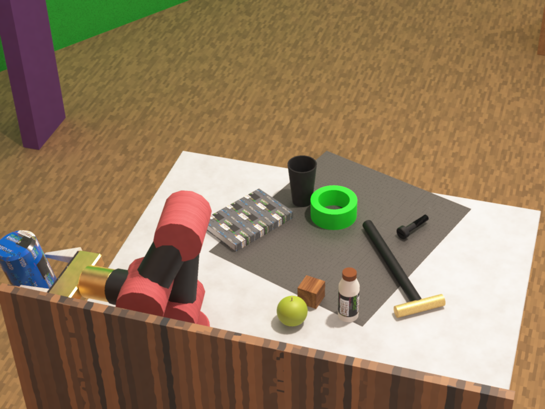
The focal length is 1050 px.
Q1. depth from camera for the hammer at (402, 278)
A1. 2.32 m

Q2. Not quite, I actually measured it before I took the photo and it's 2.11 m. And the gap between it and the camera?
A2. 2.11 m

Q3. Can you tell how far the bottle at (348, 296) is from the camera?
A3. 2 m

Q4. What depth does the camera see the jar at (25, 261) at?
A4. 1.91 m

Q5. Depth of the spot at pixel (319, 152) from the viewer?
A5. 3.81 m

